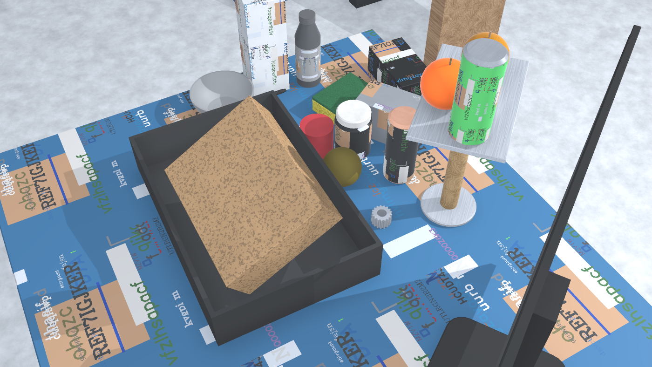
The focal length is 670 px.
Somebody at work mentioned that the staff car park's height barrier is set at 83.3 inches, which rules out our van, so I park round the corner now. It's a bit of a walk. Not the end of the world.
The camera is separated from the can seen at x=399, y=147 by 41.7 inches.
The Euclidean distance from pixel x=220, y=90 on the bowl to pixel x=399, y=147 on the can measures 15.7 inches.
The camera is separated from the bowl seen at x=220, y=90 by 50 inches.
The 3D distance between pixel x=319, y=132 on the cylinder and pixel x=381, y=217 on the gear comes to 7.4 inches.
